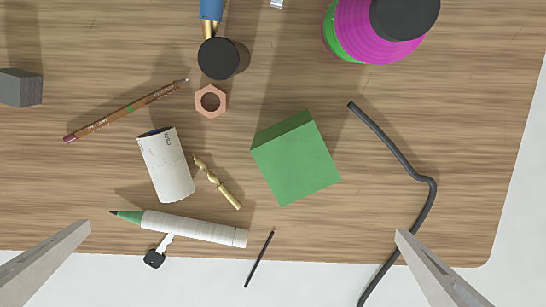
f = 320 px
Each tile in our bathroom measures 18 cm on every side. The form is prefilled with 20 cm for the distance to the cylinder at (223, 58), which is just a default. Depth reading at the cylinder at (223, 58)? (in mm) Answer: 195
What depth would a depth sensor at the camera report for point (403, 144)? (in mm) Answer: 290
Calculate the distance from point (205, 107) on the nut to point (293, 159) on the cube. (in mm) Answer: 93
